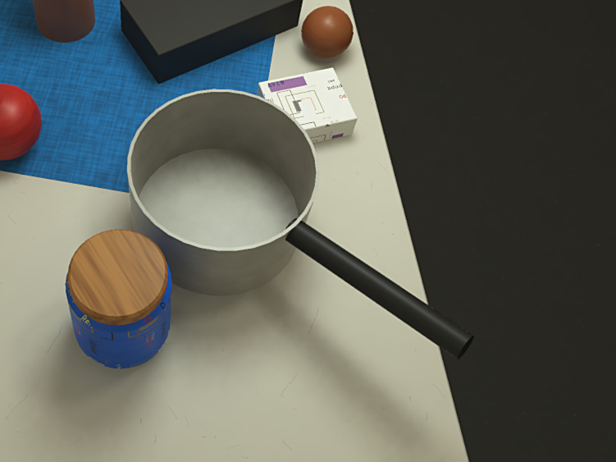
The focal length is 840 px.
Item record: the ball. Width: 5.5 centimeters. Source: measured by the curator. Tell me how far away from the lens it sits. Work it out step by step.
True size ≈ 5.5 cm (as stated)
Edge pixels: (308, 50), (345, 13)
Size in pixels = √((345 - 308)² + (50 - 13)²) = 52 px
Depth = focal length · true size / size in pixels = 840 · 5.5 / 52 = 88.8 cm
